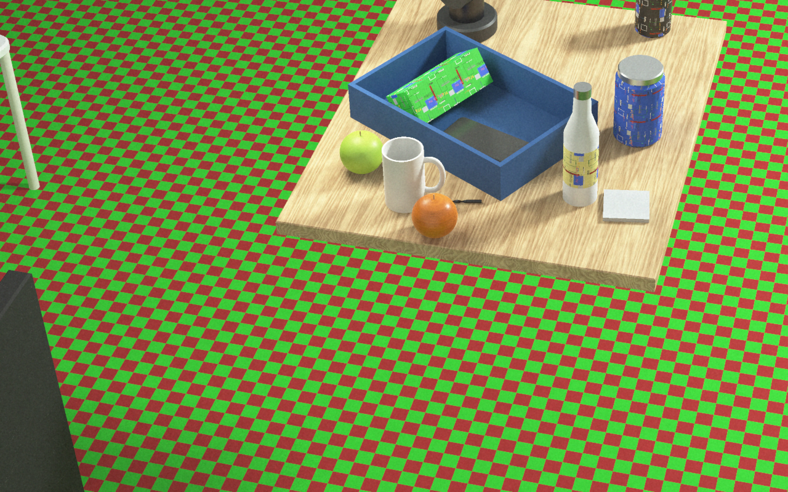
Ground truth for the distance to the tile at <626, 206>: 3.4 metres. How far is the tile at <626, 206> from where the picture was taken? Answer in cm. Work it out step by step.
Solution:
Depth = 340.0 cm, as given
Answer: 340.0 cm
